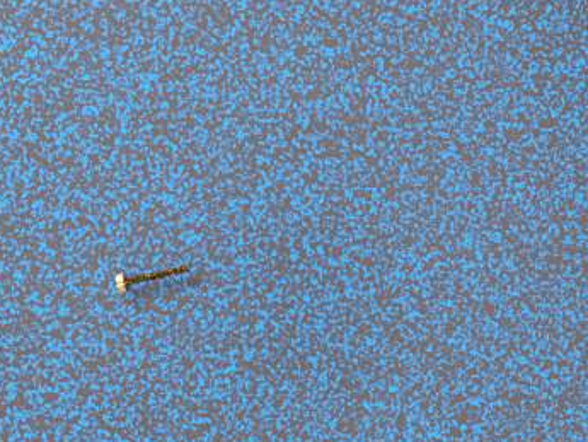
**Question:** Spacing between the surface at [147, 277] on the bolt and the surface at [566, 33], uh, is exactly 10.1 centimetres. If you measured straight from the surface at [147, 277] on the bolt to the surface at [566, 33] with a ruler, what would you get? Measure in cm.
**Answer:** 10.1

